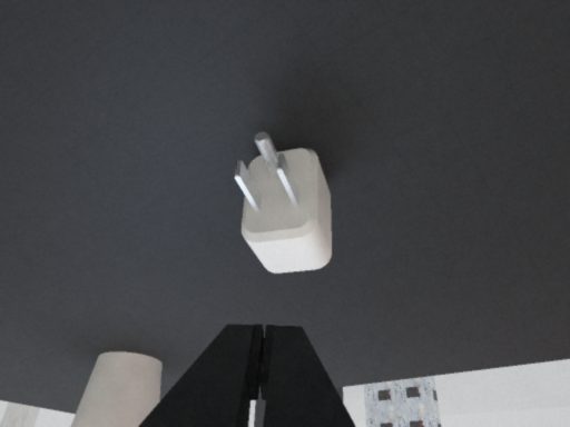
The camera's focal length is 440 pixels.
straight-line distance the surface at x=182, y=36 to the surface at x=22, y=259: 176 mm
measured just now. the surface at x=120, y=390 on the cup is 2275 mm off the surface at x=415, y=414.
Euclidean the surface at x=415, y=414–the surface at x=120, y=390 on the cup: 2275 mm
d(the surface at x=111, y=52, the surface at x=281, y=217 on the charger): 62 mm
